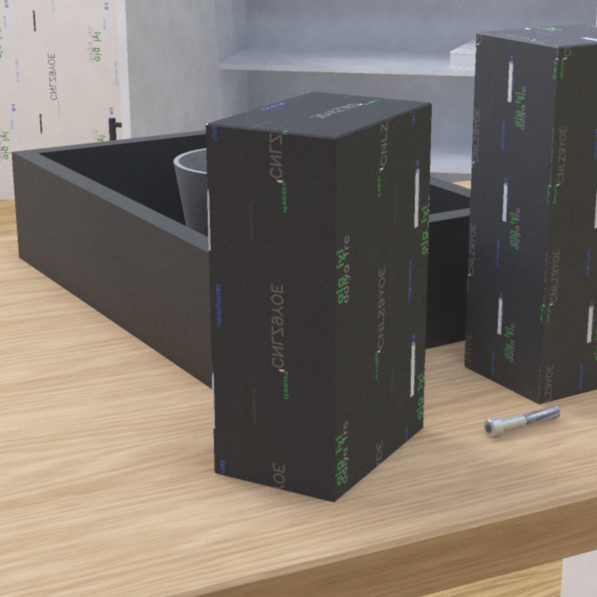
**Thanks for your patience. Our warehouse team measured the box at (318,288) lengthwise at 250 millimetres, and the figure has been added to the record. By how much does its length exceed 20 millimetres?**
230 millimetres

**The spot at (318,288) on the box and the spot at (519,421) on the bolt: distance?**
206 millimetres

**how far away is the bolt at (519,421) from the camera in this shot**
902 millimetres

